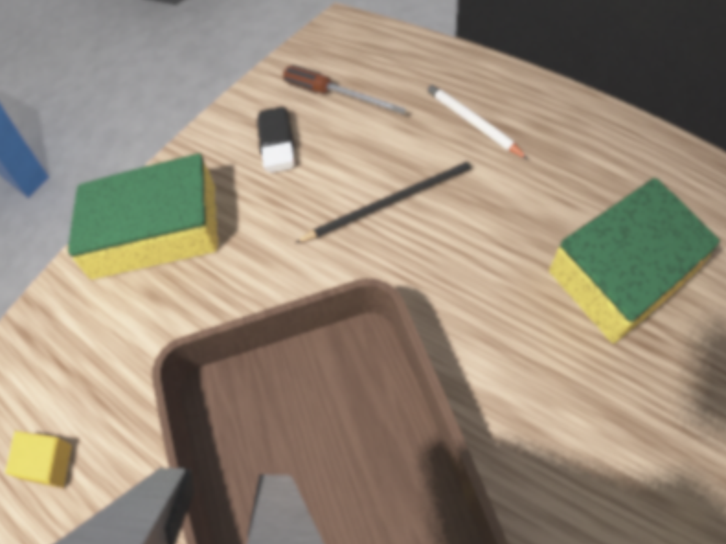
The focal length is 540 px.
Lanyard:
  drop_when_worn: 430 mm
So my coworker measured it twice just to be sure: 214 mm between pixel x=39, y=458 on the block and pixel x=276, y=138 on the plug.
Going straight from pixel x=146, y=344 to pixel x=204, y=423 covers 55 mm.
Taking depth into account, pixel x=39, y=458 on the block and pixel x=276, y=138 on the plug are 214 mm apart.
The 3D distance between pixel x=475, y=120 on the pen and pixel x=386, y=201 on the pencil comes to 82 mm.
